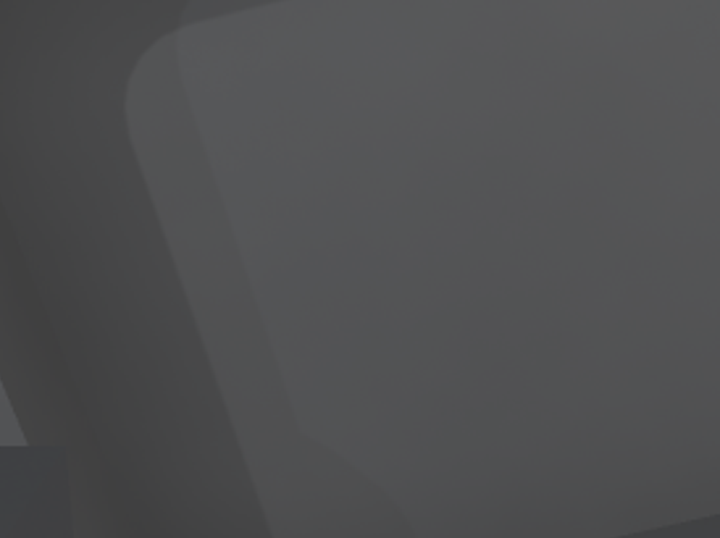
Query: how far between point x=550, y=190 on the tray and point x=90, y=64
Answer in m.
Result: About 0.115 meters.
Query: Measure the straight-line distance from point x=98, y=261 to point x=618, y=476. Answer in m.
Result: About 0.148 meters.
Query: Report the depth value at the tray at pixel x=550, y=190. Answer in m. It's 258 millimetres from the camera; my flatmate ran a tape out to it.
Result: 0.258 meters.
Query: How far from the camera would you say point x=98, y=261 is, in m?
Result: About 0.276 meters.
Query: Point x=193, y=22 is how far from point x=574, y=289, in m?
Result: About 0.119 meters.
